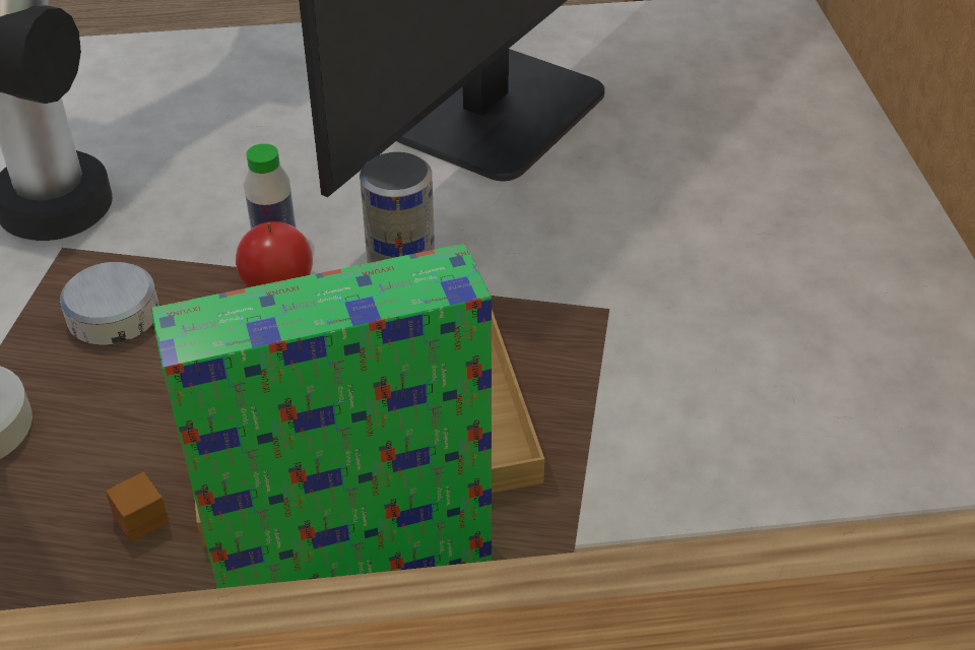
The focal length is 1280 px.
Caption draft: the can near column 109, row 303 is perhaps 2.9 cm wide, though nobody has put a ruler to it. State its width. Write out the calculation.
Depth ≈ 116.8 cm
Opposite edges: (64, 315), (156, 292)
Size in pixels = sqrt((156 - 64)^2 + (315 - 292)^2) = 95 px
Physical size = depth * size in pixels / focal length = 116.8 * 95 / 1280 = 8.7 cm
